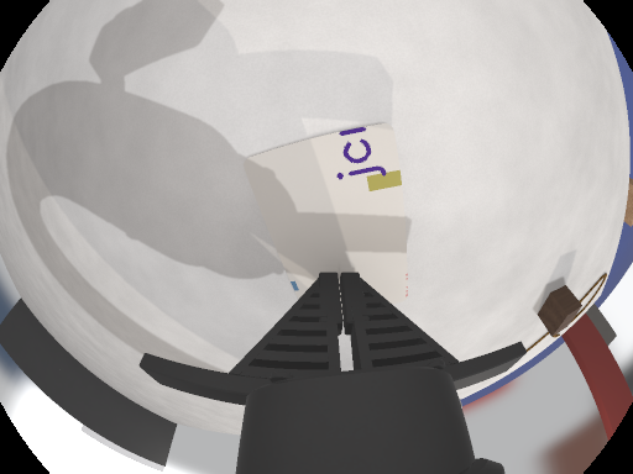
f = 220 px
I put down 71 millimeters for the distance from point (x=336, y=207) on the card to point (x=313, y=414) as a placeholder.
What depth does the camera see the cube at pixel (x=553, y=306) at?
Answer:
104 millimeters
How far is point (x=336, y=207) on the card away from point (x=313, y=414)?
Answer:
67 millimeters
